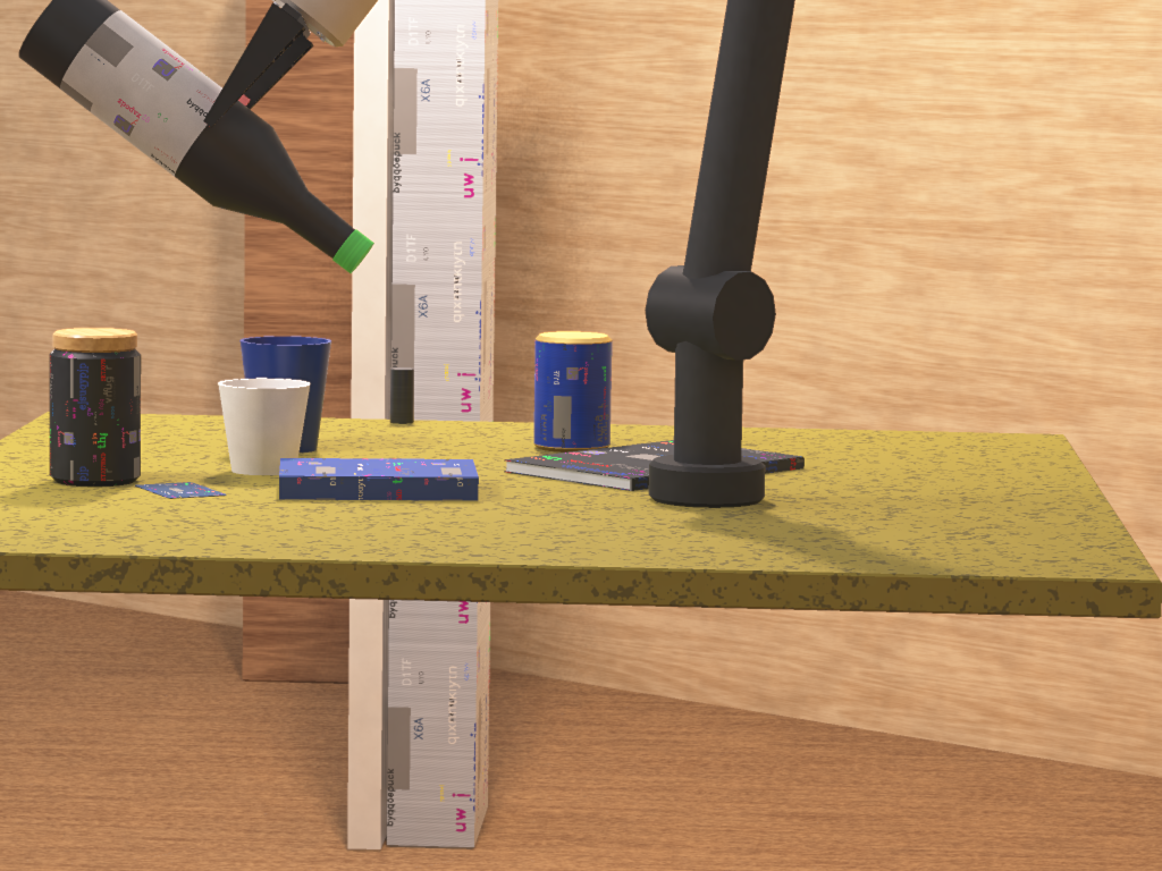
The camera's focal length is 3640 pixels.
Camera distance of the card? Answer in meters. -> 3.18 m.
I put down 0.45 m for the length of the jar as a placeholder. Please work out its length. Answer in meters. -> 0.14 m.
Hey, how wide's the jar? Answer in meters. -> 0.08 m.
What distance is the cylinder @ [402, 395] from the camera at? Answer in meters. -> 3.69 m.
